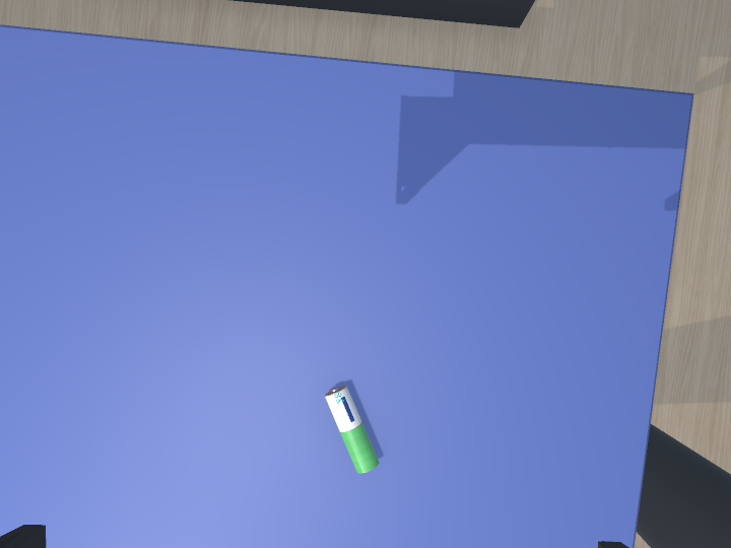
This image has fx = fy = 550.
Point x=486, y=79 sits 325 mm from the camera.
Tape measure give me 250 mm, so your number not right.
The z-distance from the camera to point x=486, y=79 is 250 mm.
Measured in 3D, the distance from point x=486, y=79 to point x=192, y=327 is 178 mm.
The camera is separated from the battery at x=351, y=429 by 246 mm.
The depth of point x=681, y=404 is 719 mm.
